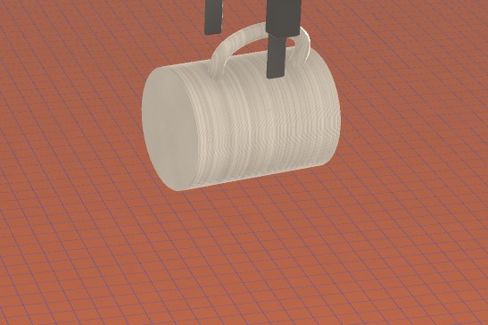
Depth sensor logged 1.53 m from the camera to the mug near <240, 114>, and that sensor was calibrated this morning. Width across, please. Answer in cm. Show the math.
Depth = 153.0 cm, as given
Opposite edges: (142, 121), (335, 85)
Apparent size = √((335 - 142)² + (121 - 85)²) = 196 px
Focal length ≈ 2350 px
Physical size = depth · apparent size / focal length = 153.0 · 196 / 2350 = 12.8 cm
